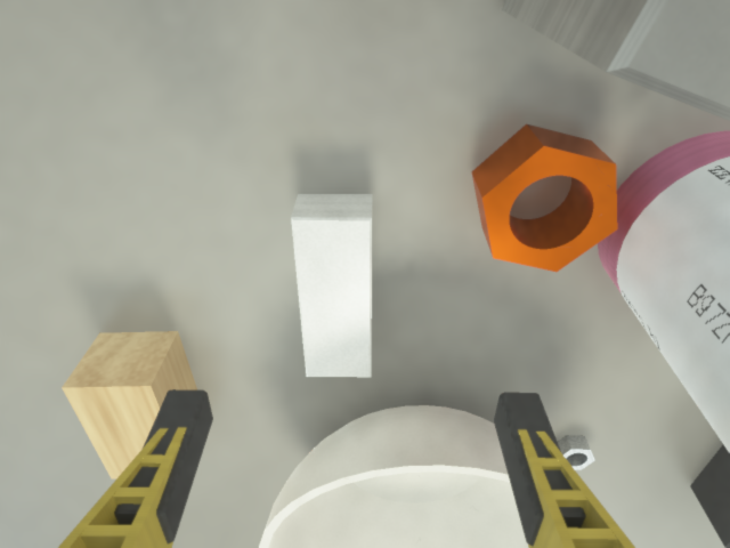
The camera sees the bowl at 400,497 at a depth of 21.9 cm.
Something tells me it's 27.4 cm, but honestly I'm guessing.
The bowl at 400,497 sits 21.9 cm from the camera.
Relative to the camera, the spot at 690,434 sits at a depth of 20 cm.
